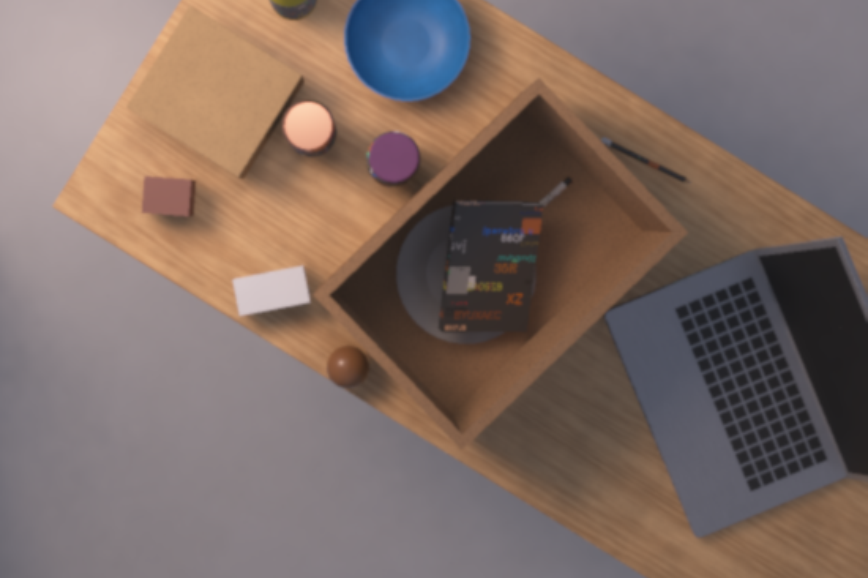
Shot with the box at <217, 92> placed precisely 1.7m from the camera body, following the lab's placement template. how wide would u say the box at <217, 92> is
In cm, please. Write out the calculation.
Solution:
Distance ≈ 170.0 cm, as given
Opposite edges: (158, 56), (274, 129)
Apparent size = √((274 − 158)² + (129 − 56)²) = 137 px
Focal length ≈ 1300 px
Real size = distance × apparent size ÷ focal length = 170.0 × 137 ÷ 1300 = 17.9 cm
